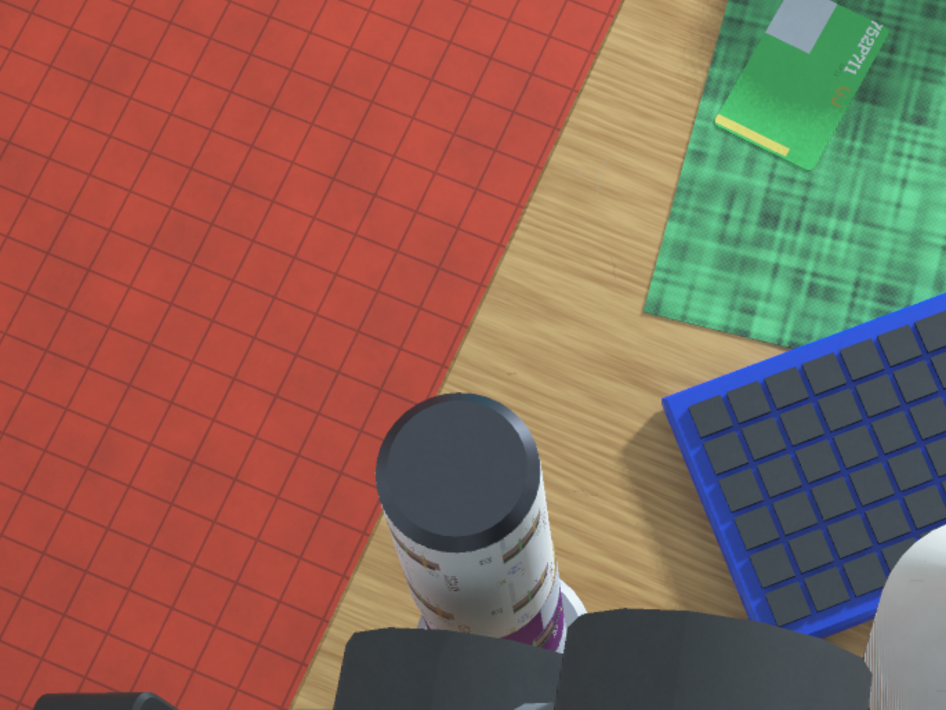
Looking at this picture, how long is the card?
~8.4 cm.

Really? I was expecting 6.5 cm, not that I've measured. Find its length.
~8.4 cm.

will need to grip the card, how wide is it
~5.3 cm.

